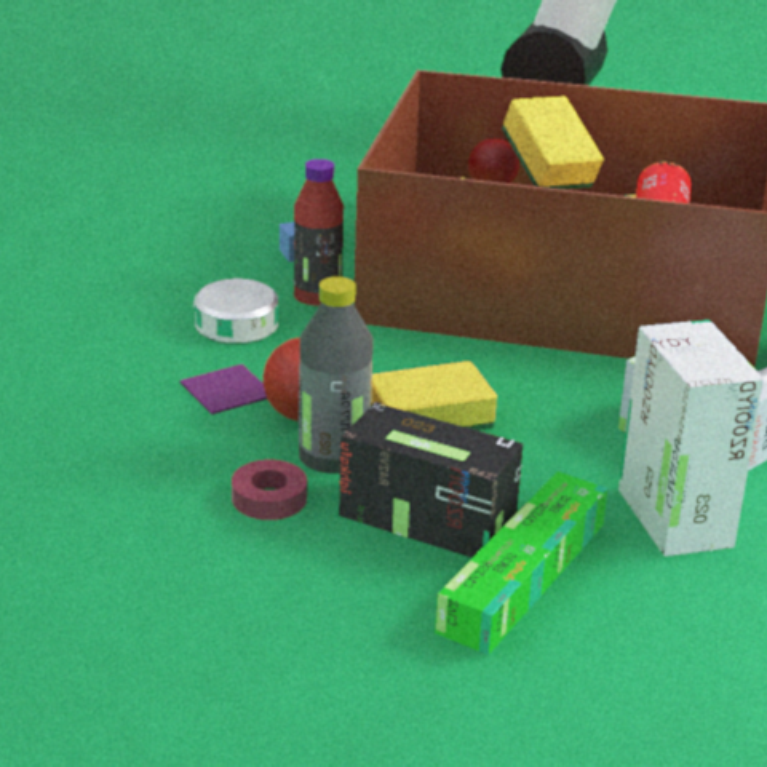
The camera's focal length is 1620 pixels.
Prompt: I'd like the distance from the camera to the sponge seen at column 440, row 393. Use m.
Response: Roughly 1.47 metres from the viewpoint.

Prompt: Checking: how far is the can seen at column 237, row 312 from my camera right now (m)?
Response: It's roughly 1.61 metres from the lens.

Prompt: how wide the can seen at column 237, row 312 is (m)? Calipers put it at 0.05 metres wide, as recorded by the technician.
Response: It's 0.05 metres, as stated.

